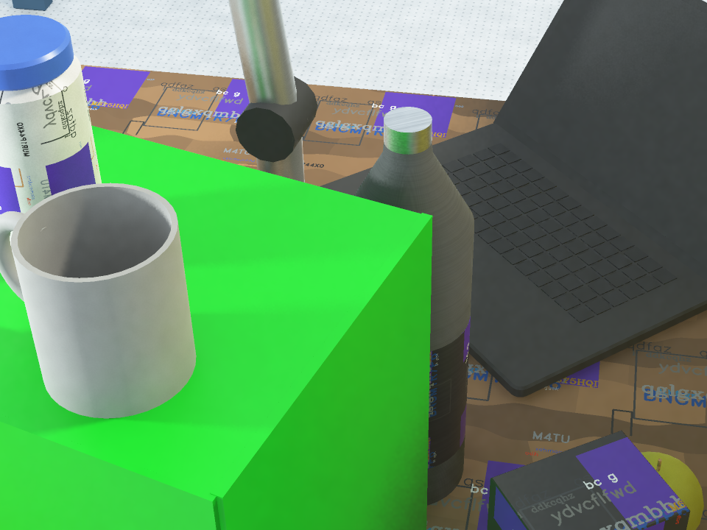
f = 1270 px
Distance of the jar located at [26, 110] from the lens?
643 mm.

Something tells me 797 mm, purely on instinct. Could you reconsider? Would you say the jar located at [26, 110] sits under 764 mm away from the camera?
Yes.

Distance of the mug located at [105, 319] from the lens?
582 mm.

